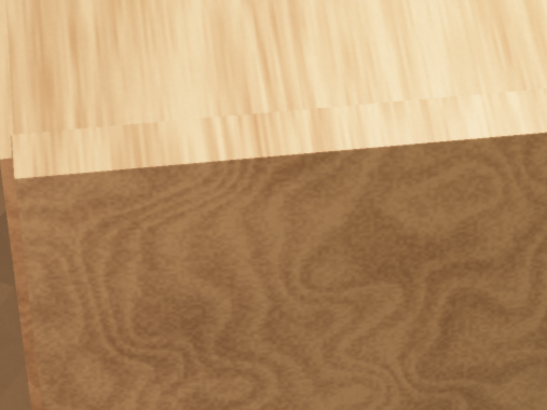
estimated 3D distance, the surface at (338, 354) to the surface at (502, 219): 6.5 cm.
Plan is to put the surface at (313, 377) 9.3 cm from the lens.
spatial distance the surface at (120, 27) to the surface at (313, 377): 11.1 cm.
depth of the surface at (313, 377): 78 cm.
